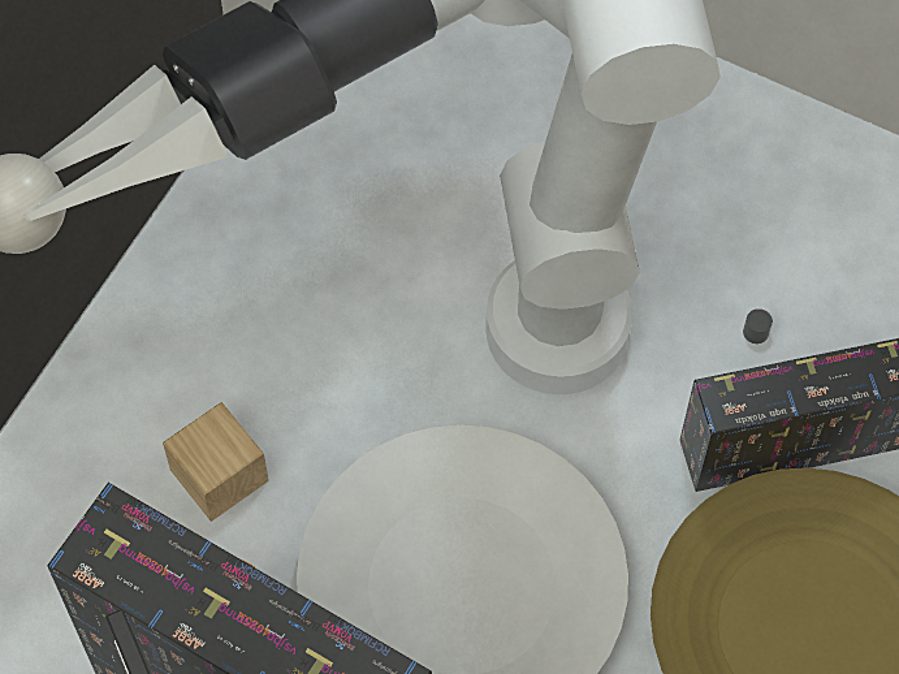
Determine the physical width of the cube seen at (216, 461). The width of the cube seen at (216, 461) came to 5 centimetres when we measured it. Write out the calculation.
True span = 5.0 cm (as stated)
So the width is 5.0 cm.
